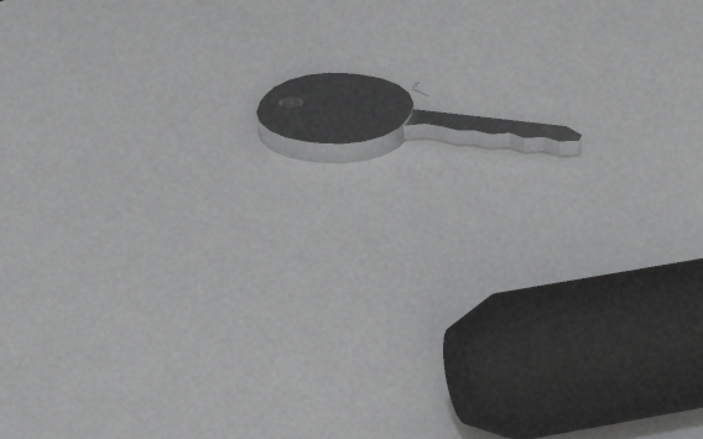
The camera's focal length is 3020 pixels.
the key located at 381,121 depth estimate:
19.2 inches
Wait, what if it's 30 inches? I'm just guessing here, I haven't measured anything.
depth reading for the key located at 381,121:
19.2 inches
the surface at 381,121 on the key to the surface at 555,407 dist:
3.8 inches
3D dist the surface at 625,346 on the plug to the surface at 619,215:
2.6 inches
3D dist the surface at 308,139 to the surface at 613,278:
3.5 inches
